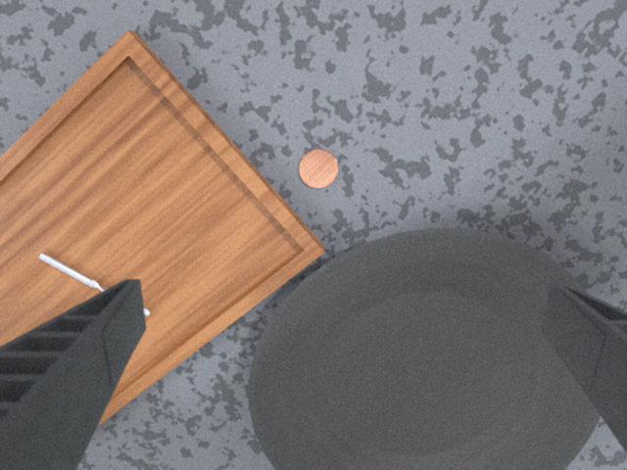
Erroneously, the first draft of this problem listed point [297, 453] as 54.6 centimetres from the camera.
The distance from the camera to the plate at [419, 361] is 29.9 centimetres.
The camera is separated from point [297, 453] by 30.7 centimetres.
